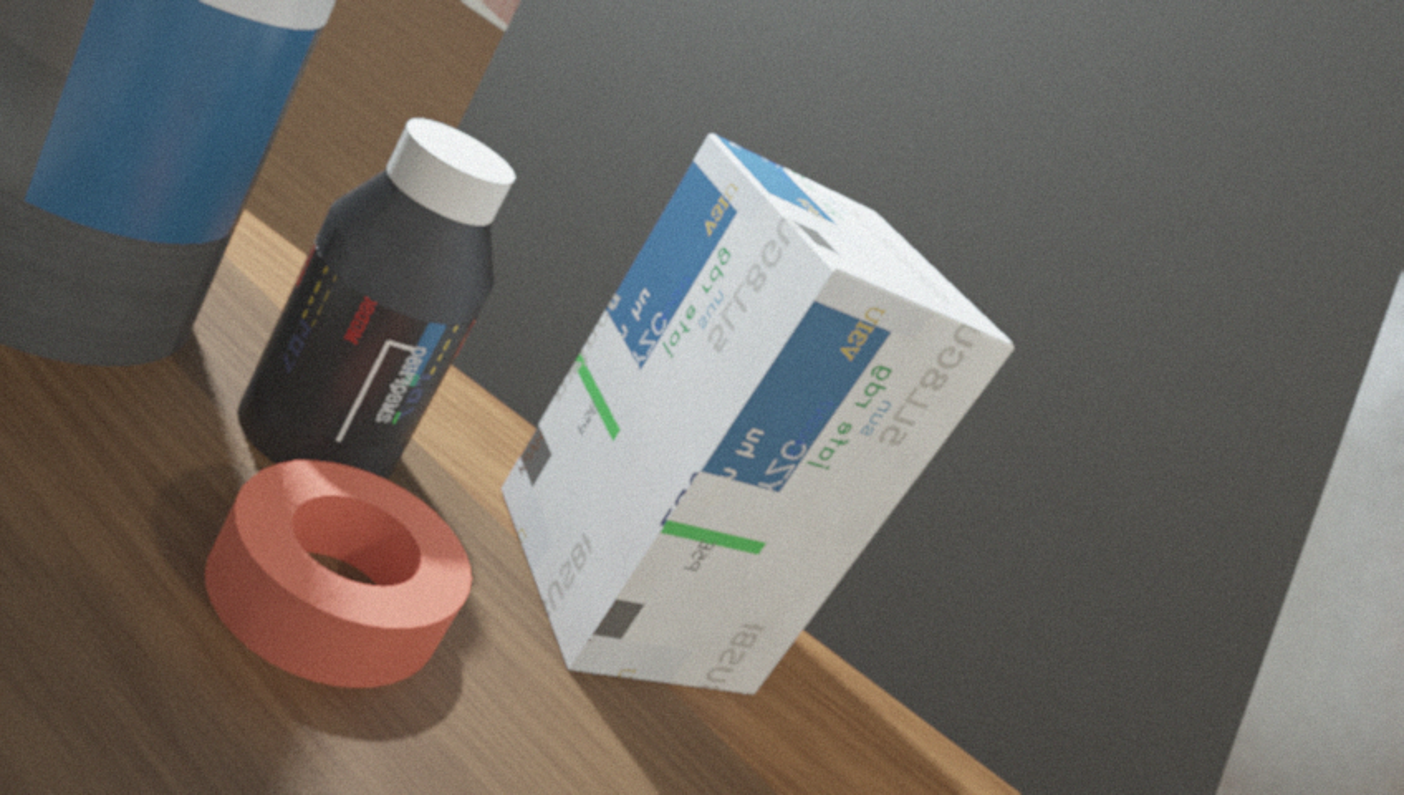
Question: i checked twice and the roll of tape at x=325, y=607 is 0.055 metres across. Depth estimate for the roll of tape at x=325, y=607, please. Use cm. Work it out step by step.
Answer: Real span ≈ 5.5 cm (your figure)
Edge pixels: (226, 520), (446, 630)
Span in pixels = √((446 − 226)² + (630 − 520)²) = 246 px
Focal length ≈ 1160 px
Distance from the camera = focal length × real span ÷ span in pixels = 1160 × 5.5 ÷ 246 = 25.9 cm
